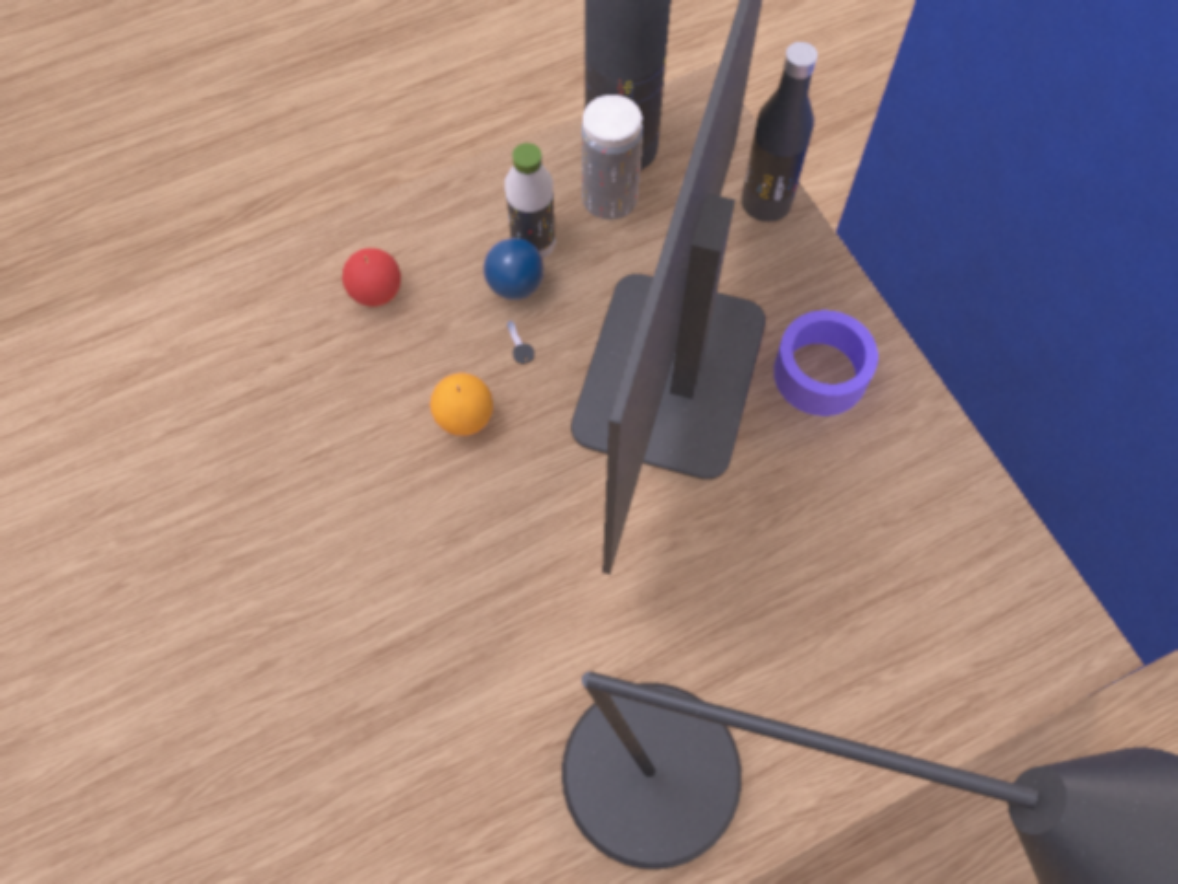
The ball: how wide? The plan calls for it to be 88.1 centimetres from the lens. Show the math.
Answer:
Depth ≈ 118.2 cm
Opposite edges: (486, 282), (539, 256)
Span in pixels = √((539 - 486)² + (282 - 256)²) = 59 px
Focal length ≈ 1110 px
Actual span = depth × span in pixels / focal length = 118.2 × 59 / 1110 = 6.3 cm
